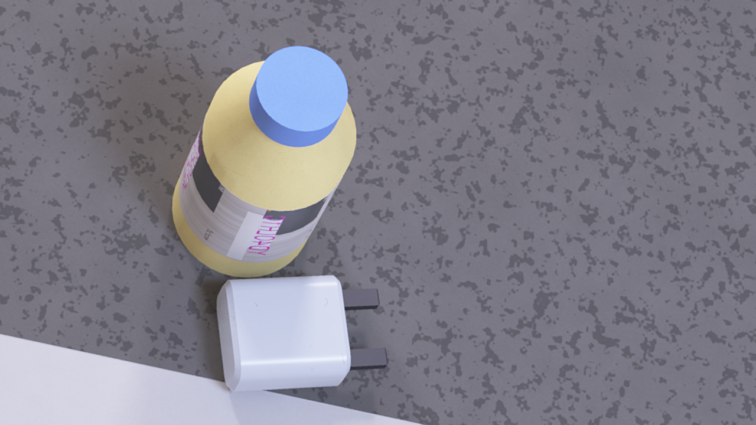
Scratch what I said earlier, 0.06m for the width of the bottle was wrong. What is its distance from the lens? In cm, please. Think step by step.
True size ≈ 4.9 cm
Edges: (200, 127), (332, 193)
Size in the image = sqrt((332 - 200)^2 + (193 - 127)^2) = 148 px
Focal length ≈ 2870 px
Distance = focal length * true size / size in the image = 2870 * 4.9 / 148 = 95.0 cm
